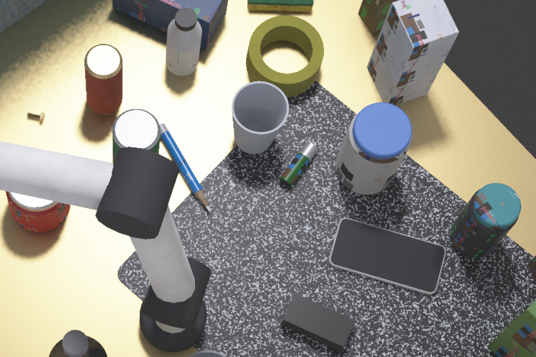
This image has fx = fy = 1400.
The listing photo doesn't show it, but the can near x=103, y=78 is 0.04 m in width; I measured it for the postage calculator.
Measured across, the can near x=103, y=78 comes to 0.04 m.
